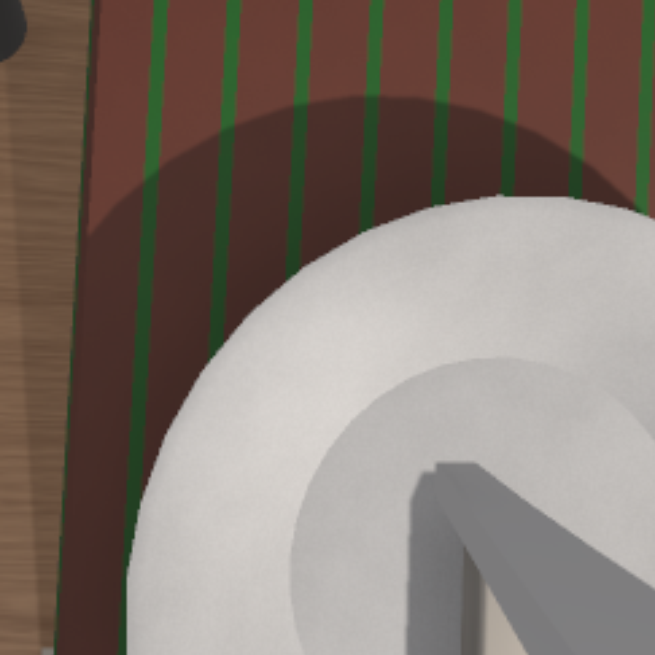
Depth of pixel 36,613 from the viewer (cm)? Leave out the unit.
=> 110.6
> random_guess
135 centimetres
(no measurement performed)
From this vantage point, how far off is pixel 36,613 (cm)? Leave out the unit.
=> 110.6
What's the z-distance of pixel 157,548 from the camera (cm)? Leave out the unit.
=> 17.4
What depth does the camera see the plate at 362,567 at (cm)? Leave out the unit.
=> 20
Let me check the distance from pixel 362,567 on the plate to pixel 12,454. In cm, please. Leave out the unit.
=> 95.1
